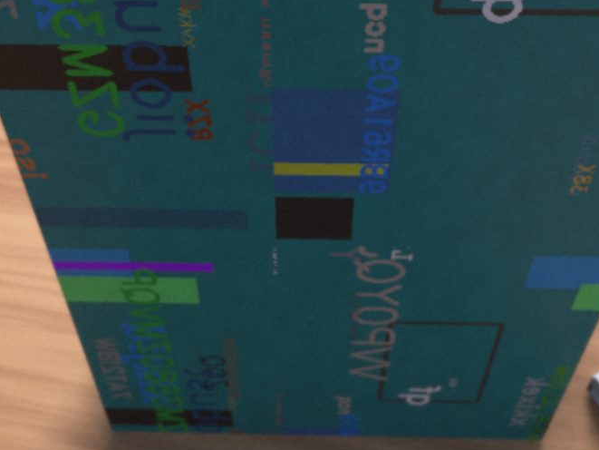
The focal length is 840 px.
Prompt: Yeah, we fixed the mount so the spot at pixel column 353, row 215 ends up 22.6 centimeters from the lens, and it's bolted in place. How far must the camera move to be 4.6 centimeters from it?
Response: That would be 18 centimeters.

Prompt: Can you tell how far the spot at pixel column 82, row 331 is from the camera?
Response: 27.2 centimeters.

